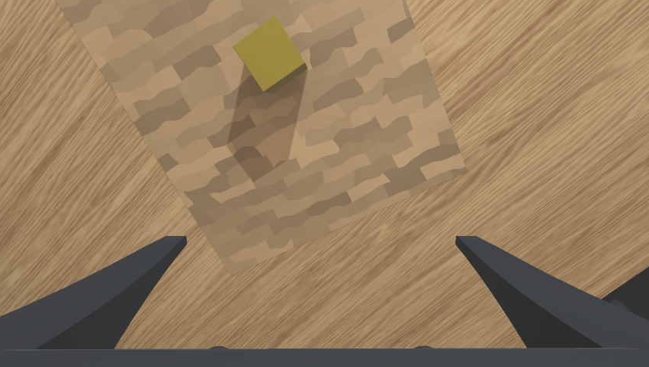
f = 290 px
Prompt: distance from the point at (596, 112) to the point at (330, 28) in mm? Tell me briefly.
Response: Around 279 mm.

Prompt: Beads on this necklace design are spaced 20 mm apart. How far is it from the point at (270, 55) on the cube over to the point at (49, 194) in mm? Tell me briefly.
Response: It comes to 289 mm.

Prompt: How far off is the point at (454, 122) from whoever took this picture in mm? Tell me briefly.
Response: About 299 mm from the camera.

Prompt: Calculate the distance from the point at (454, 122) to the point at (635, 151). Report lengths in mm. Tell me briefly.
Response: Straight line: 194 mm.

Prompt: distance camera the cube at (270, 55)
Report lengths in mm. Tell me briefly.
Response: Around 242 mm.

